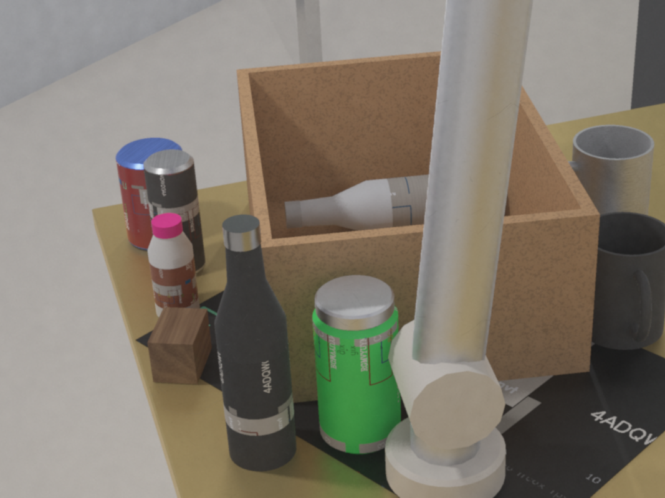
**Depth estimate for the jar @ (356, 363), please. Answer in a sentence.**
The distance from the camera to the jar @ (356, 363) is 106.7 centimetres.

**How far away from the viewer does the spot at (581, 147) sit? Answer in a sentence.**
The spot at (581, 147) has a depth from the camera of 140.9 centimetres.

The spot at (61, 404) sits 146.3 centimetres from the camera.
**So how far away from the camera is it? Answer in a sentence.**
The depth of the spot at (61, 404) is 146.3 centimetres.

